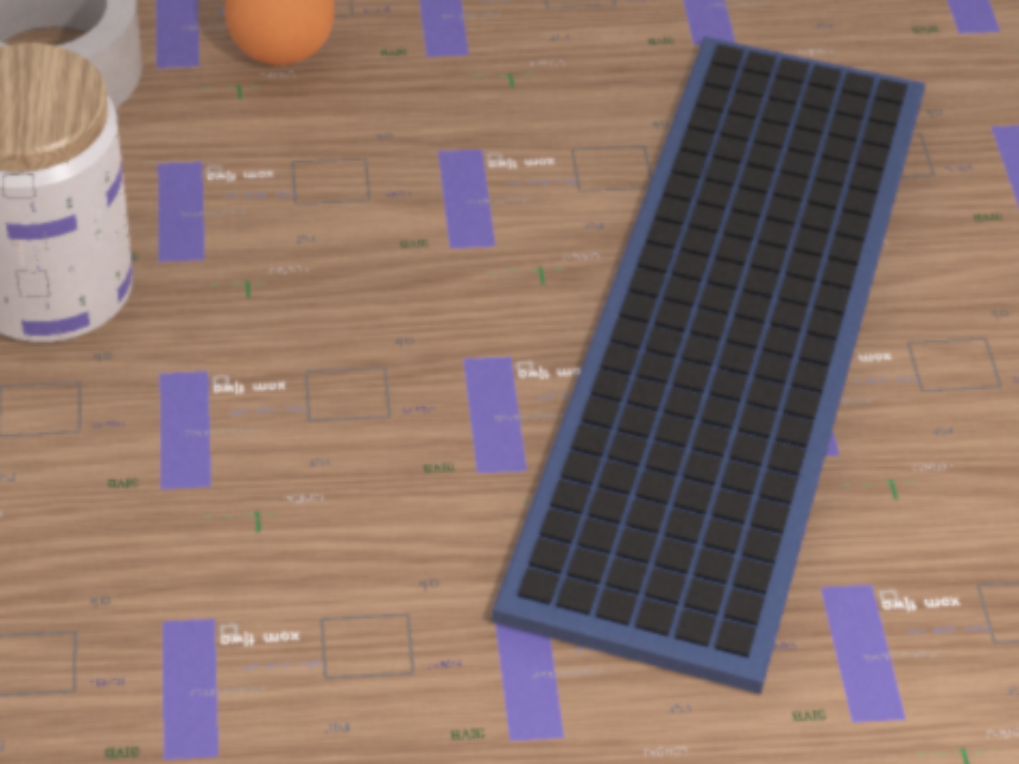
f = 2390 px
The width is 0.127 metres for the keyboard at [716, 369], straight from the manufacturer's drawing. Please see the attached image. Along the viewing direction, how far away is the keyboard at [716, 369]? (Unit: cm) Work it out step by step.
Actual span ≈ 12.7 cm (as stated)
Edges: (601, 323), (842, 389)
Span in the image = √((842 − 601)² + (389 − 323)²) = 250 px
Depth = focal length × actual span / span in the image = 2390 × 12.7 / 250 = 121.4 cm
